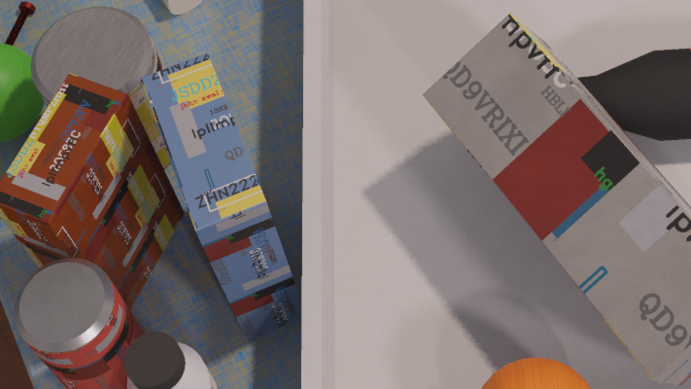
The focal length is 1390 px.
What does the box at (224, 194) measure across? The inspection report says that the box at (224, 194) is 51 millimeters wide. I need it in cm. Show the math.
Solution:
True span ~ 5.1 cm (from the question)
No estimate is needed, so the answer is 5.1 cm.
